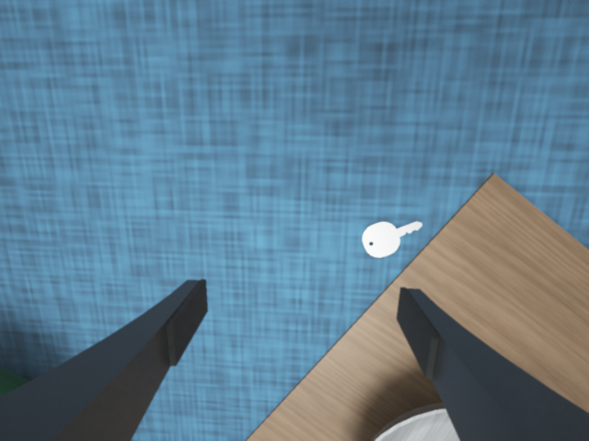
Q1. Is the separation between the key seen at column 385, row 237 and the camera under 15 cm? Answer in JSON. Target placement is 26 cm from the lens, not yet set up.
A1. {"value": false}

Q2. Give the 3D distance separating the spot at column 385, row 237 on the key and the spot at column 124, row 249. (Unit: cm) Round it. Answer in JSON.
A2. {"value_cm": 21}

